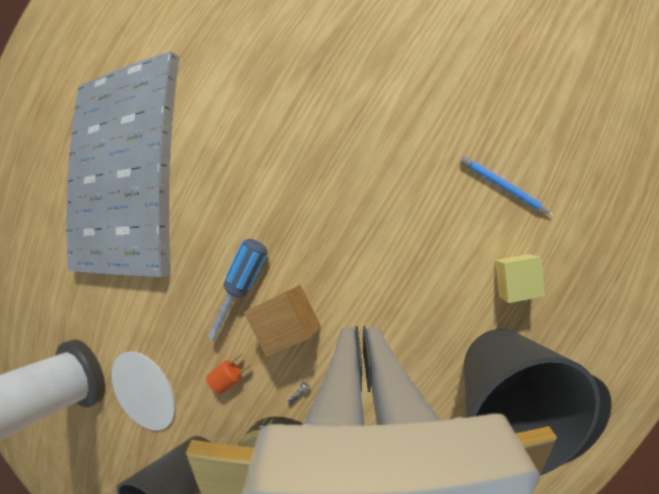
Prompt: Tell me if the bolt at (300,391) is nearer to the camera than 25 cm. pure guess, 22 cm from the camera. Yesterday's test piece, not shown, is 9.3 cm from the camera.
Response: no

